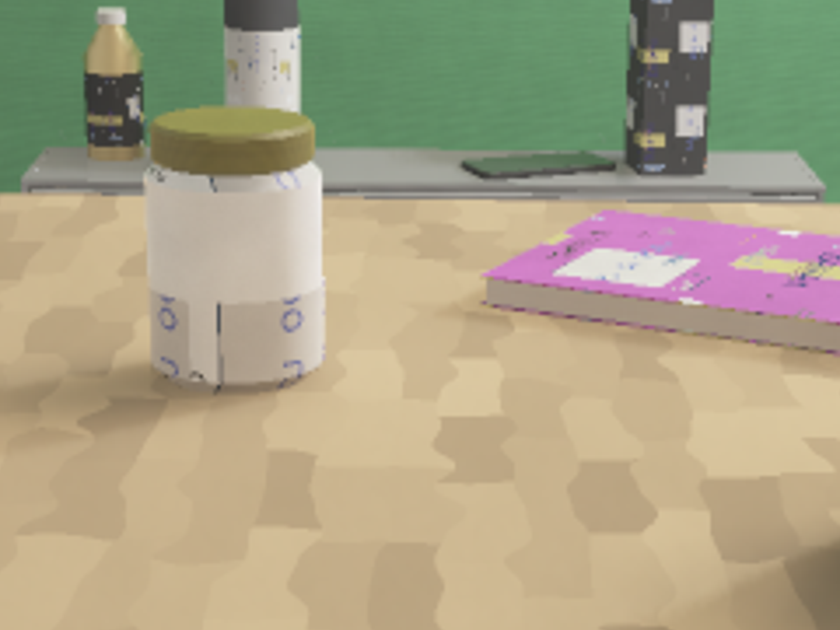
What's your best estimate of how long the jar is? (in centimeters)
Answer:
10.4 centimeters.
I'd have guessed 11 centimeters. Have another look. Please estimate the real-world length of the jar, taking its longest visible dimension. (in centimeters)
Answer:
10.4 centimeters.
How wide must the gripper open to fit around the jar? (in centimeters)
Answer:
6.2 centimeters.
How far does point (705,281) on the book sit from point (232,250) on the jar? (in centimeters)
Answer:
22.7 centimeters.
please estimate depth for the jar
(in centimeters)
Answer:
78.2 centimeters.
